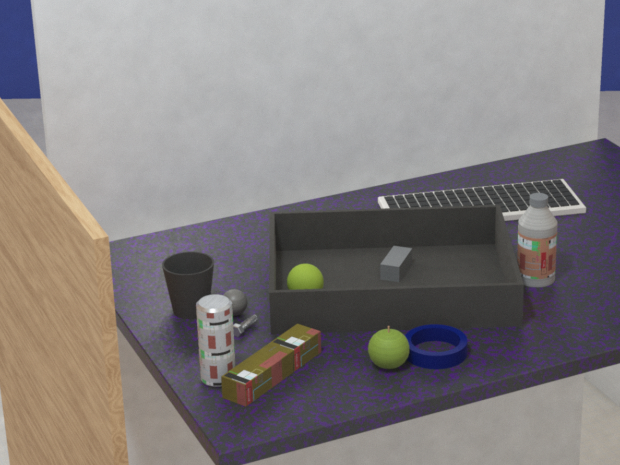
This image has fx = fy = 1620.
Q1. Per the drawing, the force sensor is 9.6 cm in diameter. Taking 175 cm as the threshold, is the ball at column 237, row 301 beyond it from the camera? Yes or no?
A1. Yes

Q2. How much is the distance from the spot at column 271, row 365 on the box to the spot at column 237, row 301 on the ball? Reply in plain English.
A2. The 3D distance between the spot at column 271, row 365 on the box and the spot at column 237, row 301 on the ball comes to 22 cm.

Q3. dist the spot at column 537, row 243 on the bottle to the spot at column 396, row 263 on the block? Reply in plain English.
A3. The spot at column 537, row 243 on the bottle and the spot at column 396, row 263 on the block are 24 cm apart.

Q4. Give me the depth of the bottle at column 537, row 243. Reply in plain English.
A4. The range from the camera to the bottle at column 537, row 243 is 266 cm.

